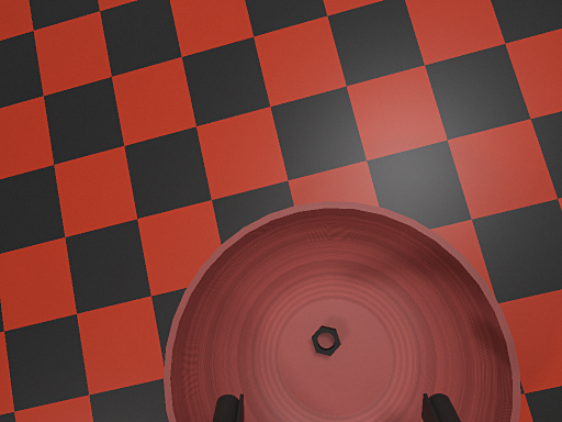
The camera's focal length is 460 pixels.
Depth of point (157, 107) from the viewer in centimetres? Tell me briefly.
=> About 26.9 cm.
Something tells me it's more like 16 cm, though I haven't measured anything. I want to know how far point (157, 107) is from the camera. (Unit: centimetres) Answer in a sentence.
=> It's roughly 26.9 cm from the lens.
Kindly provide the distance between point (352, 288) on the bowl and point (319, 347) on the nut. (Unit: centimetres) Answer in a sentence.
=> They're about 3.4 cm apart.
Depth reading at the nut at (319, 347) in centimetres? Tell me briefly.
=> Roughly 22.9 cm from the viewpoint.
